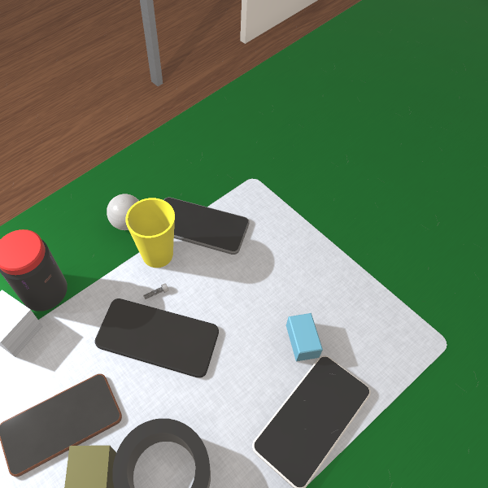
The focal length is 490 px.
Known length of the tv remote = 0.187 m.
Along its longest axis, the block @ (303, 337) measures 0.058 m.
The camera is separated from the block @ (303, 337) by 0.632 m.
